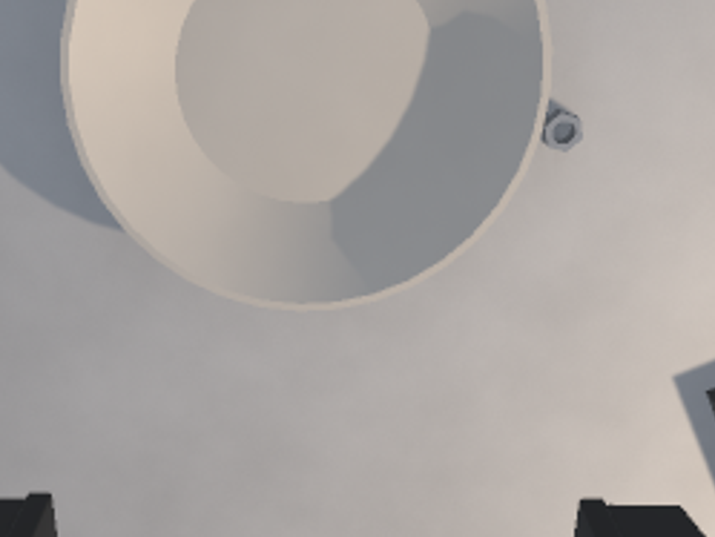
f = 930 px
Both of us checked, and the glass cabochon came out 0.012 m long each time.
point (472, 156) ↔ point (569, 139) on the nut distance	0.038 m
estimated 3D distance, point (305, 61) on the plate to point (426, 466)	0.181 m
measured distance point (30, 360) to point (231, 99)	0.141 m
